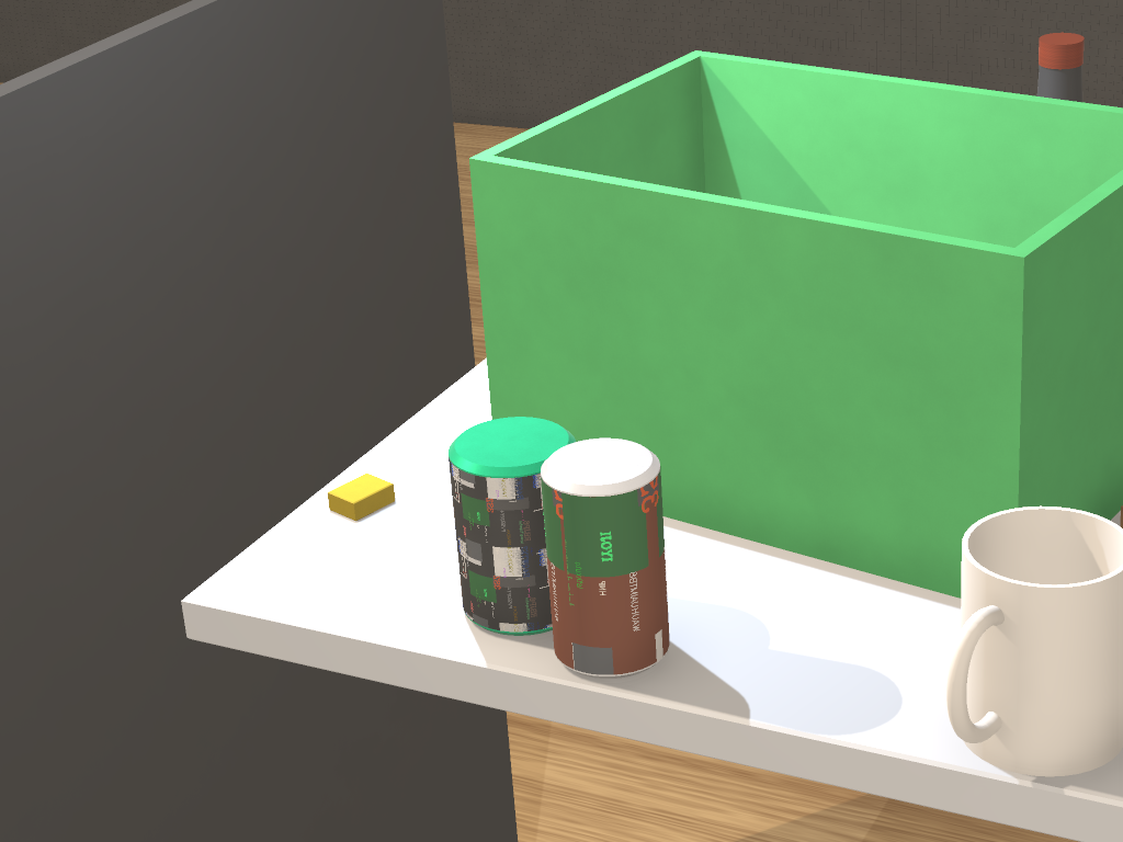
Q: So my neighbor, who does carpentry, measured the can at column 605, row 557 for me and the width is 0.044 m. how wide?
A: 0.044 m
